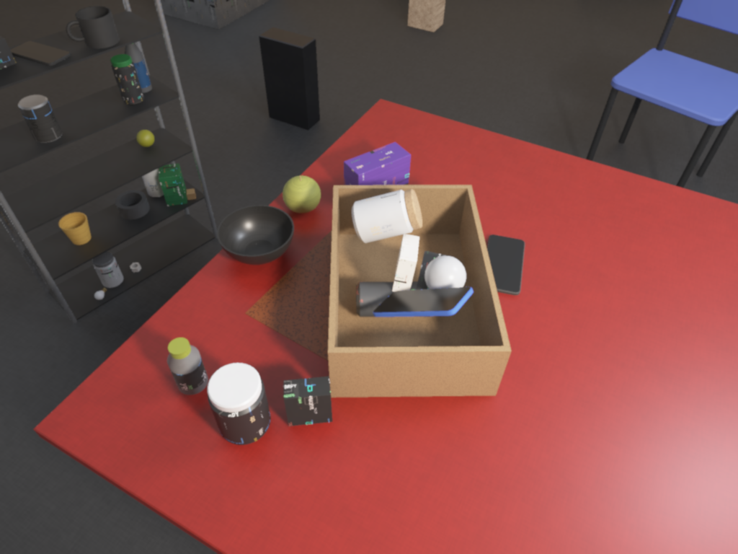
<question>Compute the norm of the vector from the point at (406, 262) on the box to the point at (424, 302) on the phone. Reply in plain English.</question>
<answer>Close to 86 millimeters.</answer>
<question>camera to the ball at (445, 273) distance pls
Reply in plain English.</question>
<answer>About 877 millimeters.</answer>
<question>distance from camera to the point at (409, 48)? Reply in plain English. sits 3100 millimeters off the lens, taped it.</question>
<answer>From what you told me, 3100 millimeters.</answer>
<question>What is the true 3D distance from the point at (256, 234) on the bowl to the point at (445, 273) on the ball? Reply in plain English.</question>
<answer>Straight line: 392 millimeters.</answer>
